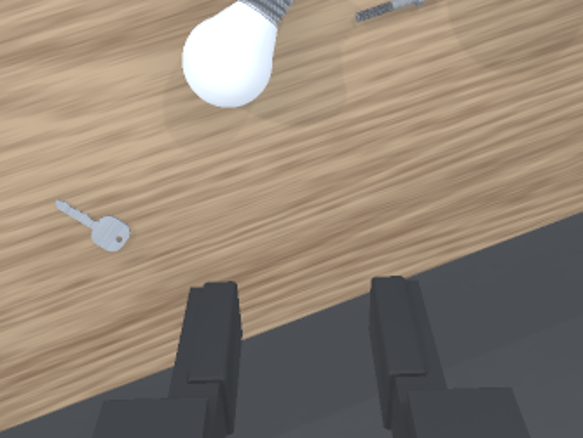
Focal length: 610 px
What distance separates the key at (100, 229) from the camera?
About 37.6cm
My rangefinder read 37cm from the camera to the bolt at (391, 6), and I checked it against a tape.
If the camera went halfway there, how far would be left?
18.5cm
